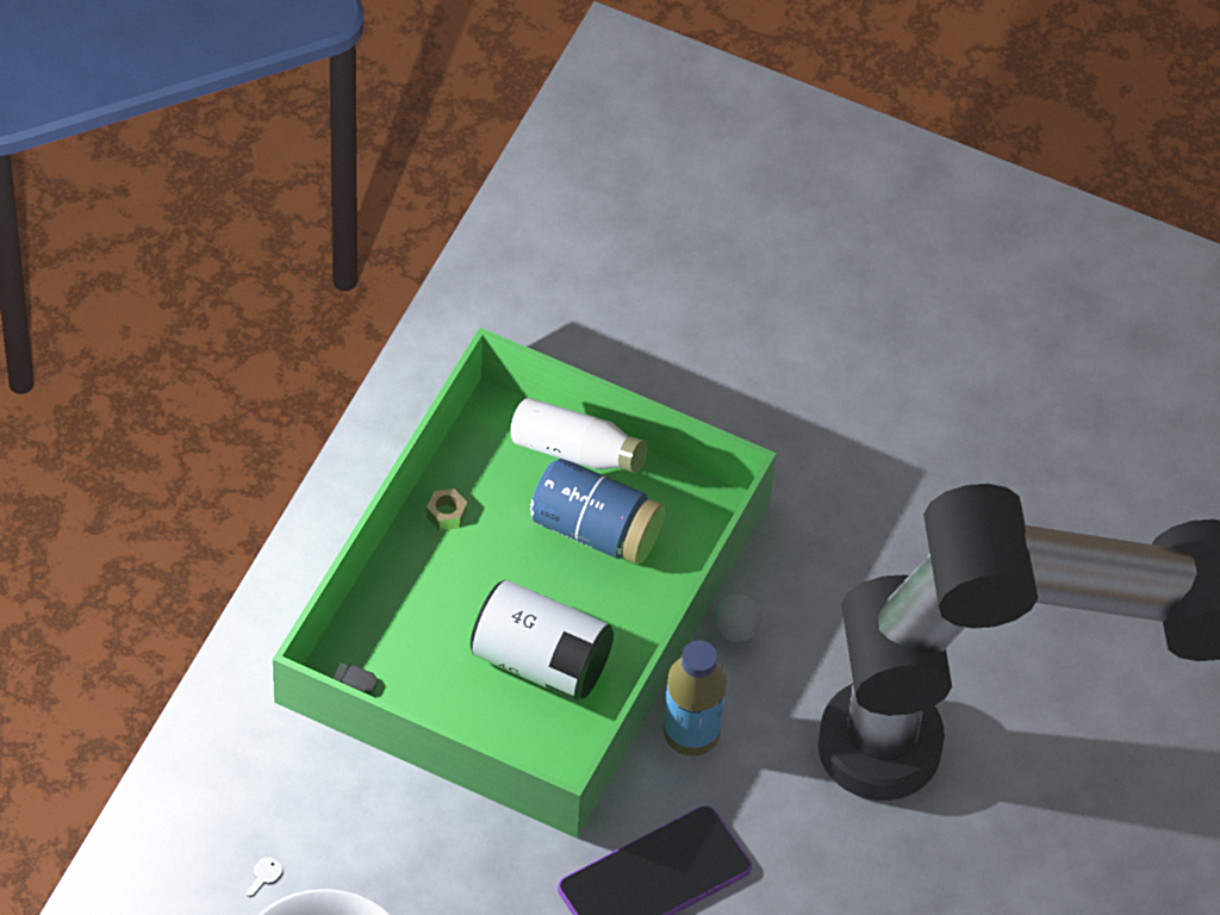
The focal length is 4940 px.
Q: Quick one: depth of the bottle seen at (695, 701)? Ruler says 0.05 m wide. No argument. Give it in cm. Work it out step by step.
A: Physical span ≈ 5.0 cm, as given
Edges: (666, 695), (723, 701)
Apparent span = sqrt((723 - 666)^2 + (701 - 695)^2) = 57 px
Depth = focal length * physical span / apparent span = 4940 * 5.0 / 57 = 433.3 cm
